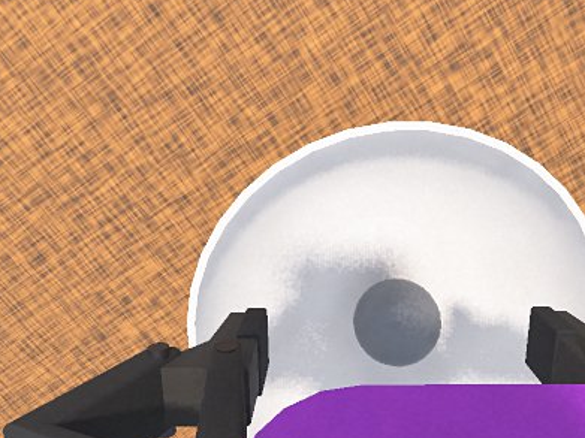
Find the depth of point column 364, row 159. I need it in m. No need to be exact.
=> 0.23
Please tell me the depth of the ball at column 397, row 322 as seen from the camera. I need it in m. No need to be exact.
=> 0.23
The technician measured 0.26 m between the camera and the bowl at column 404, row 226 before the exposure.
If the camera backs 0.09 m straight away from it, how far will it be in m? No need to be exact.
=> 0.35
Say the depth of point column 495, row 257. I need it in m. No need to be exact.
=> 0.25
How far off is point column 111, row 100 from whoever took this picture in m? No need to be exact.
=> 0.25
